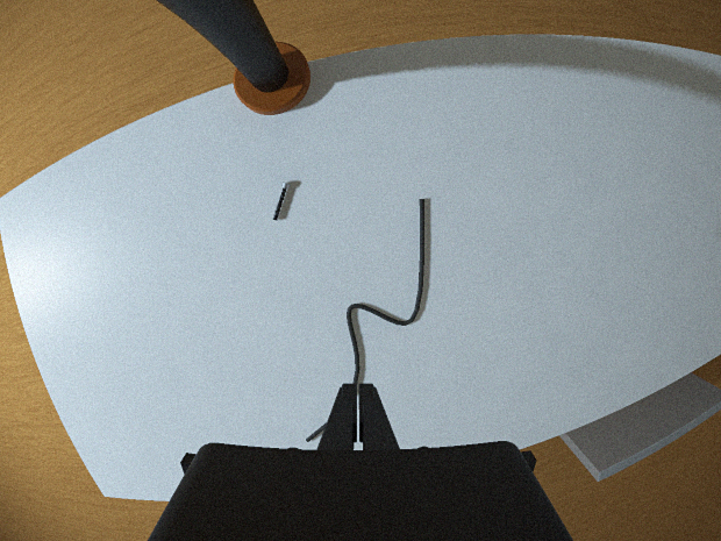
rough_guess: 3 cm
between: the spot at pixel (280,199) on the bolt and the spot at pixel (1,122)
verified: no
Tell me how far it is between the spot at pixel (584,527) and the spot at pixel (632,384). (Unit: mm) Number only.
1830
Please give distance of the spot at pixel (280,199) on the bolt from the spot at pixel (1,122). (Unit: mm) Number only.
1880
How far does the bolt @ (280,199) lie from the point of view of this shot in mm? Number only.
403
